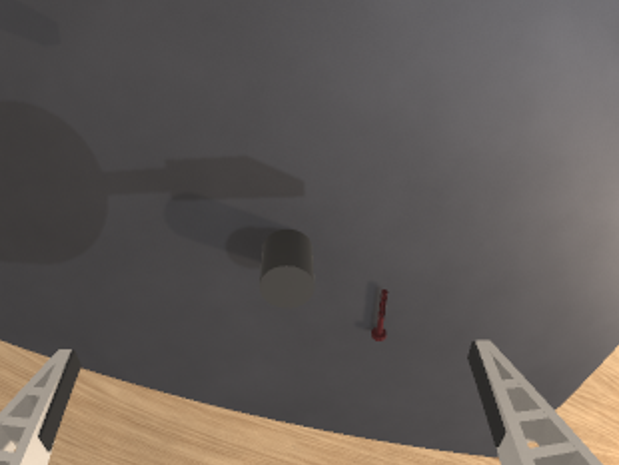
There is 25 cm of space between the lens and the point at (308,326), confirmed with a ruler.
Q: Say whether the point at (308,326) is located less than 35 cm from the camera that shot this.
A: Yes.
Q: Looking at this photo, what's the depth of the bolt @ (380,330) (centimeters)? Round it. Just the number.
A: 25
